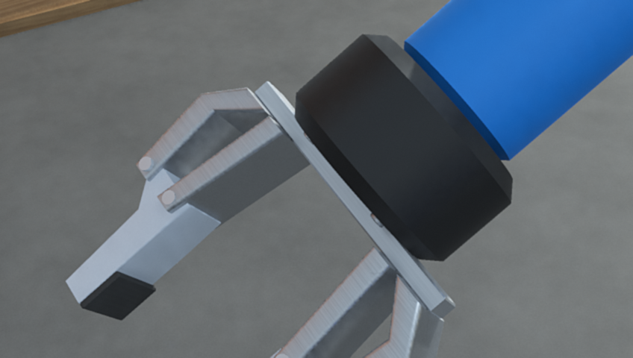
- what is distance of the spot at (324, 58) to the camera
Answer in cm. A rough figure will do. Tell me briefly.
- 66 cm from the camera.
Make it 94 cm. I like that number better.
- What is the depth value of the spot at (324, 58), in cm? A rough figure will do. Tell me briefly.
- About 66 cm from the camera.
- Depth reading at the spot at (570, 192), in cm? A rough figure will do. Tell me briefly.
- 52 cm, roughly.
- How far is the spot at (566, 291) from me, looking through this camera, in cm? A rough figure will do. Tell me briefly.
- It's roughly 45 cm from the lens.
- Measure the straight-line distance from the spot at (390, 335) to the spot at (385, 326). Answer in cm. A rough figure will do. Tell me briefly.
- Roughly 18 cm in a straight line.
